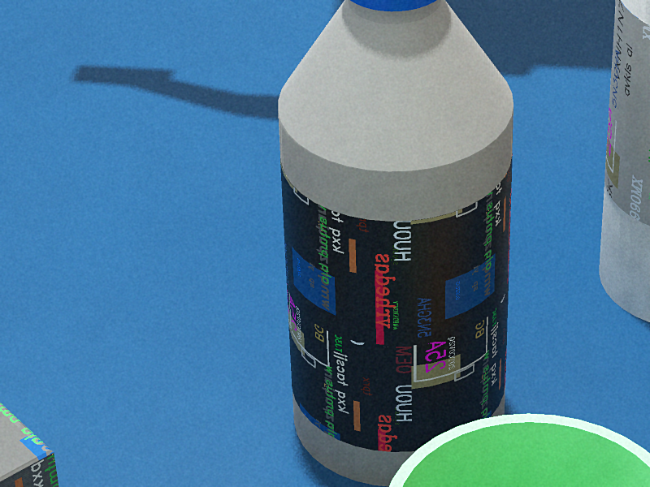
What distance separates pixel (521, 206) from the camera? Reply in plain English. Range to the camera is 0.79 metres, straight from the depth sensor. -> The z-distance from the camera to pixel (521, 206) is 0.79 metres.
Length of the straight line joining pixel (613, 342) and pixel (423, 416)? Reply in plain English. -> From pixel (613, 342) to pixel (423, 416) it is 0.098 metres.
